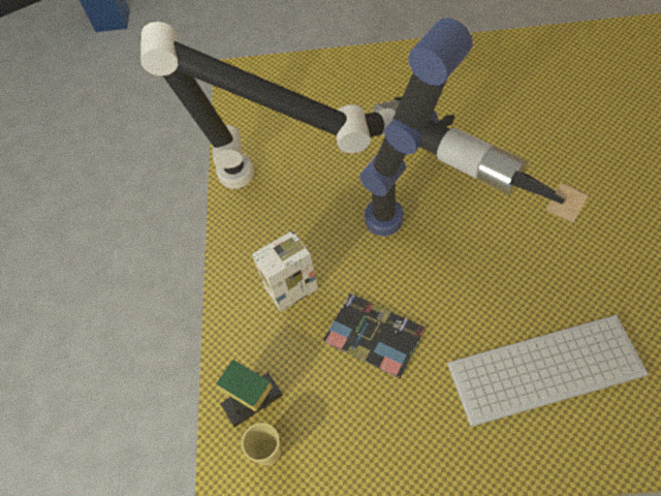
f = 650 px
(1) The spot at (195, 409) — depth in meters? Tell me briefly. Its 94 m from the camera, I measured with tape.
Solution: About 2.02 m, going by the photo. Is 94 m a typo?
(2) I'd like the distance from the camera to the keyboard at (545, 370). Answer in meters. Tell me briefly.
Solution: Around 1.27 m.
